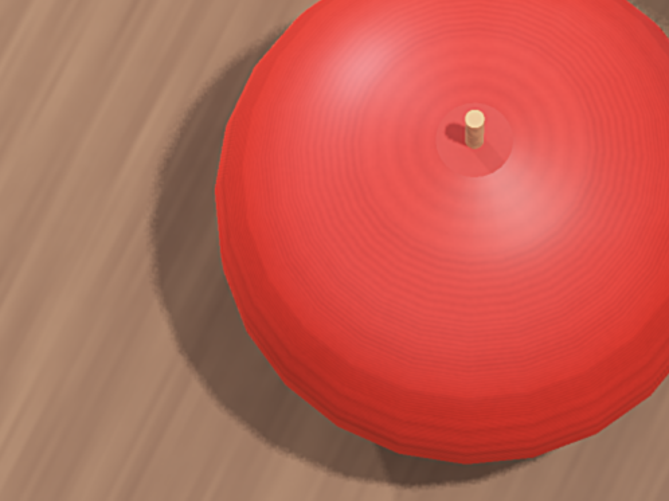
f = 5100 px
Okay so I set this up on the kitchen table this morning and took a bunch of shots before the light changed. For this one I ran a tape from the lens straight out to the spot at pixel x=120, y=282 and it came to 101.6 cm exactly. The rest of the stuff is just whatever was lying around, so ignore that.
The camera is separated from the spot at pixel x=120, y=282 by 101.6 cm.
